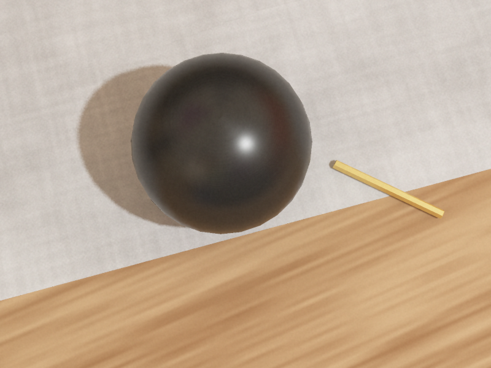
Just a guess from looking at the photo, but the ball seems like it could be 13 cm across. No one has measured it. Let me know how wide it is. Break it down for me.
Distance ≈ 25.9 cm
Opposite edges: (144, 189), (298, 96)
Apparent size = √((298 - 144)² + (189 - 96)²) = 180 px
Focal length ≈ 730 px
True size = distance × apparent size / focal length = 25.9 × 180 / 730 = 6.4 cm
